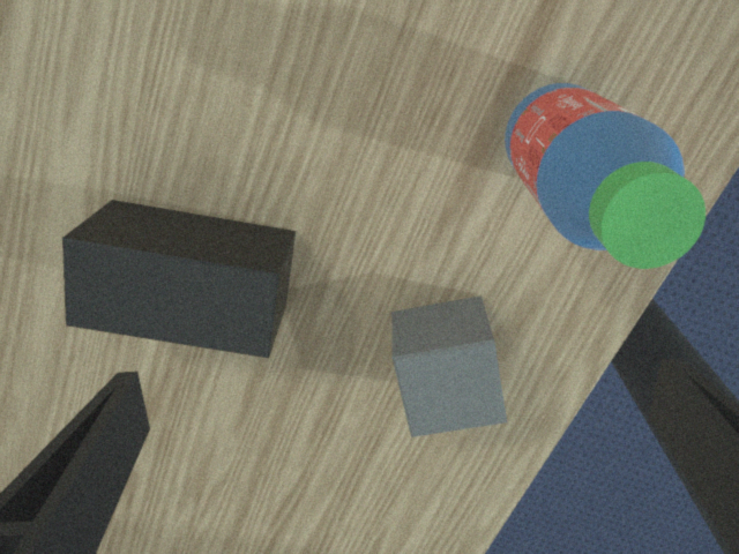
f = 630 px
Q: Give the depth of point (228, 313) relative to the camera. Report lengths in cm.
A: Maybe 27.7 cm.
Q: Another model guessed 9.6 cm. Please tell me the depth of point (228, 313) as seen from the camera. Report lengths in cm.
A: Maybe 27.7 cm.
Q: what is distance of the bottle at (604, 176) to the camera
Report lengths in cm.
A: It's about 19.6 cm away.
